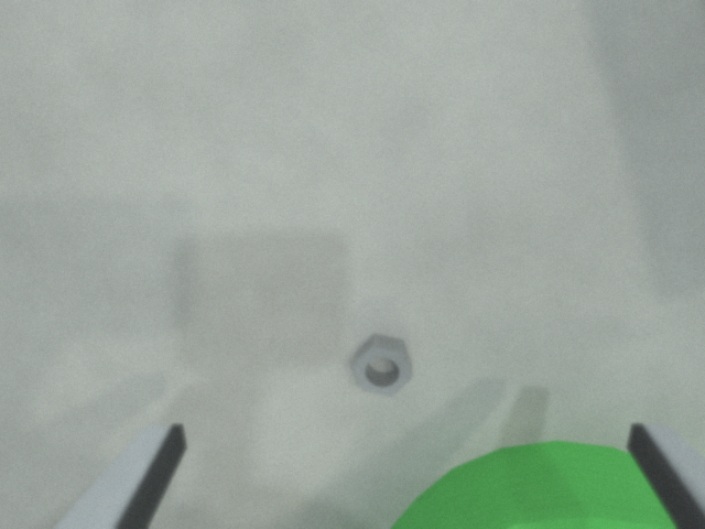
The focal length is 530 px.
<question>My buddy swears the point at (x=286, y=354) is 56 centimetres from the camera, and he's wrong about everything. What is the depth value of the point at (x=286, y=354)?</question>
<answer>Depth: 13.6 centimetres.</answer>
